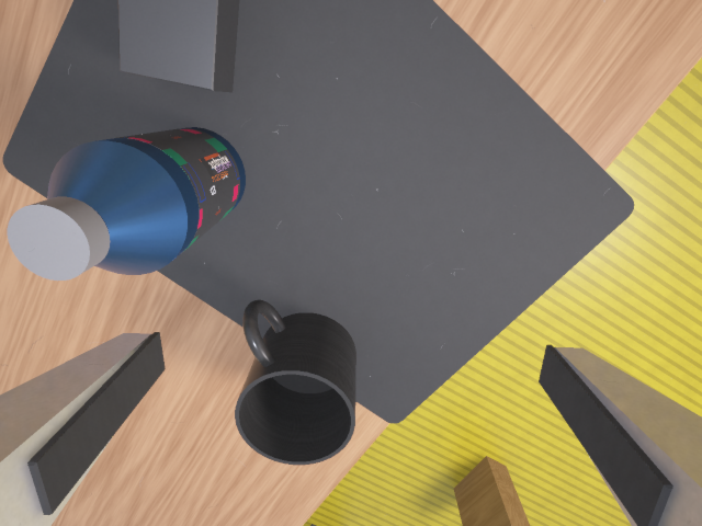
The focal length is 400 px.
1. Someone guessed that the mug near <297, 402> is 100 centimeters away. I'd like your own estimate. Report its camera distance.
34.4 centimeters
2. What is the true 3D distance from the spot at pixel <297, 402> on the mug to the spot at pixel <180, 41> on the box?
27.7 centimeters
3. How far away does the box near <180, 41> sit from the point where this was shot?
22.2 centimeters
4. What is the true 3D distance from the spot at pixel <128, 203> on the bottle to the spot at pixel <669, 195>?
128.4 centimeters
